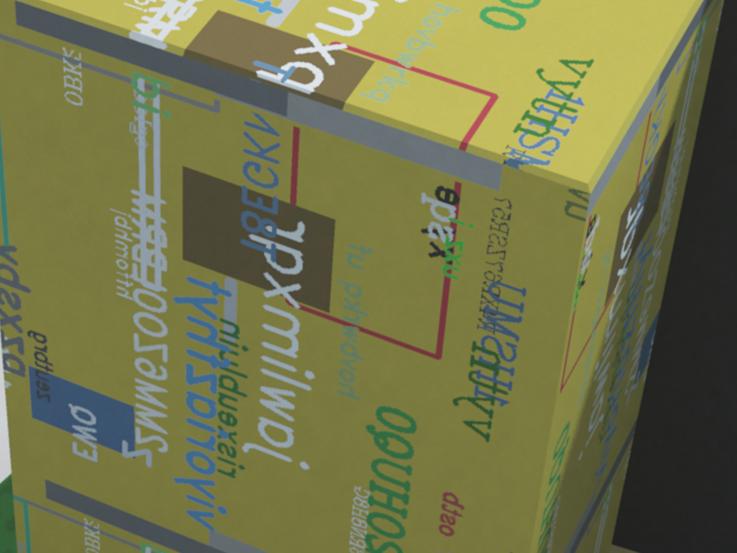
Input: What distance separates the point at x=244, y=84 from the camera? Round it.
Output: 31 centimeters.
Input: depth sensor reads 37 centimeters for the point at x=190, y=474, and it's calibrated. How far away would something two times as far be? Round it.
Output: 74 centimeters.
